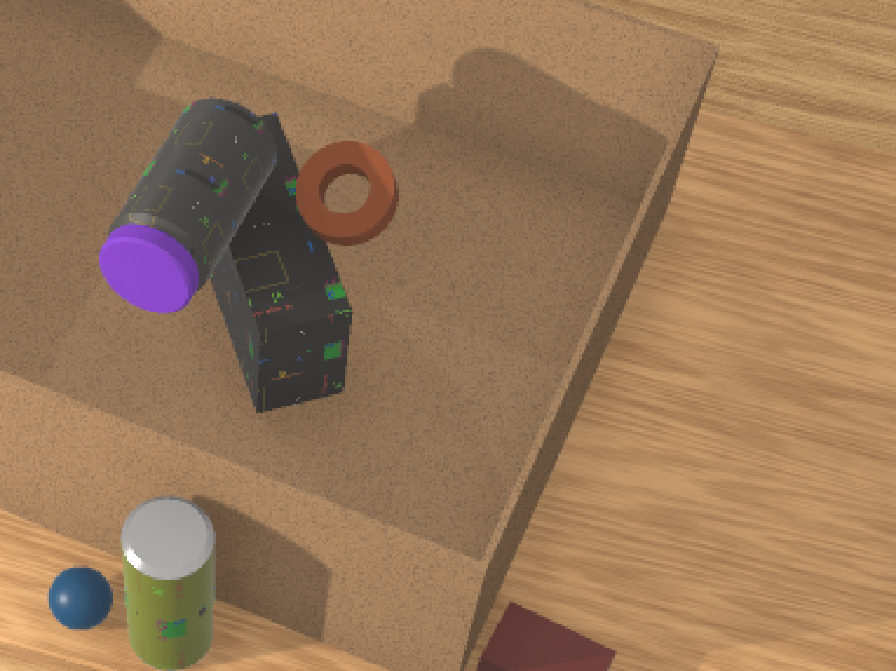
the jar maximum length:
0.14 metres
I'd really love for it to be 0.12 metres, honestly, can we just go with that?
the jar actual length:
0.14 metres
